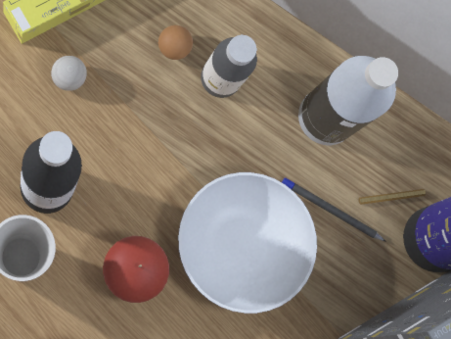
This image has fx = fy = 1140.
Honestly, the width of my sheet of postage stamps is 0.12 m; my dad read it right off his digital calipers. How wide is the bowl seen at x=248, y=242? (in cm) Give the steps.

Distance ≈ 125.0 cm
Opposite edges: (179, 242), (316, 242)
Apparent size = 316 - 179 = 137 px
True size = distance × apparent size / focal length = 125.0 × 137 / 1140 = 15.0 cm
